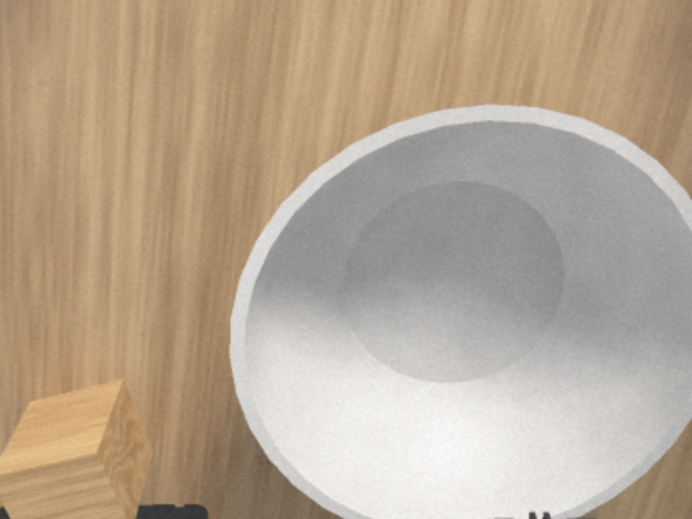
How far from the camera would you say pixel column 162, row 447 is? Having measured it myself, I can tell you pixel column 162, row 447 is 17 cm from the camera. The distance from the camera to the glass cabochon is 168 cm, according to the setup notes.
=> 17 cm
